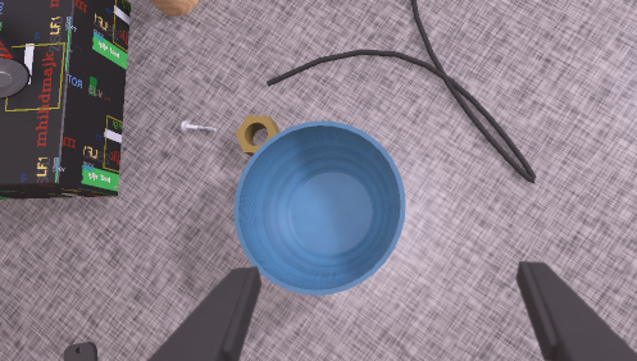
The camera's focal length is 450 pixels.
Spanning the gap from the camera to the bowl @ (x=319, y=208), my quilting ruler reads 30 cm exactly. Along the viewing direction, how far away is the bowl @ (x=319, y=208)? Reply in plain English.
30 cm, going by the figure you gave.
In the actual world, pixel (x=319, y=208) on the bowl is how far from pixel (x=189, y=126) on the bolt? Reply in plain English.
I get 11.3 cm.
